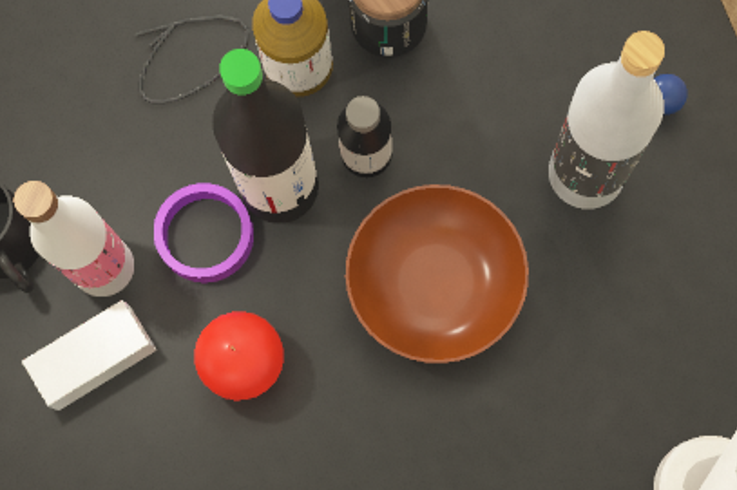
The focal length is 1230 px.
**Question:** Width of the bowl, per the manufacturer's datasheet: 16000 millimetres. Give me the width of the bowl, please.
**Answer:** Roughly 170 millimetres. The 16000 millimetres figure must have the wrong number or unit.

